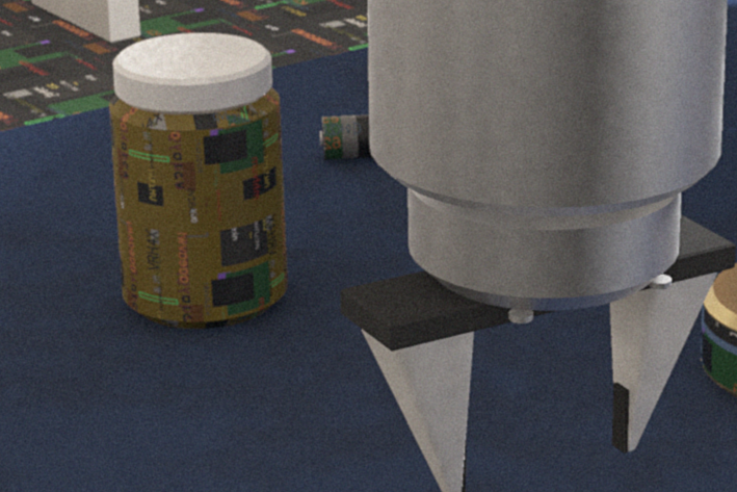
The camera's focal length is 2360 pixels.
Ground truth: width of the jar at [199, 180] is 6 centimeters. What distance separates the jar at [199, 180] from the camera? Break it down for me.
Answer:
Physical span ~ 6.0 cm (as stated)
Endpoints: (114, 184), (282, 177)
Span in pixels = sqrt((282 - 114)**2 + (184 - 177)**2) = 168 px
Depth = focal length * physical span / span in pixels = 2360 * 6.0 / 168 = 84.3 cm
